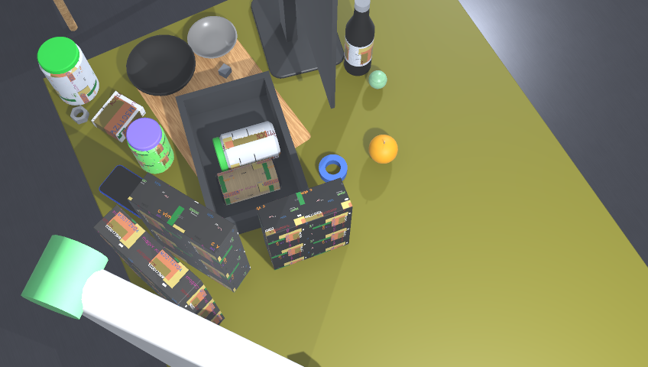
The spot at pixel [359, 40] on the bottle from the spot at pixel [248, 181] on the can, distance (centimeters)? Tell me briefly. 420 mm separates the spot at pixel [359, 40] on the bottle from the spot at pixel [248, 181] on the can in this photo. According to the information above, 42 cm.
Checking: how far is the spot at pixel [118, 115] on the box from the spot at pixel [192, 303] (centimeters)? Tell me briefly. Straight line: 62.4 cm.
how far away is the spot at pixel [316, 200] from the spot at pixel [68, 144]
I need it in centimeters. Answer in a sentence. I get 157.4 cm.
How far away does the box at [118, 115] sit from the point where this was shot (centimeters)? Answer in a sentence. That's 177.4 cm.
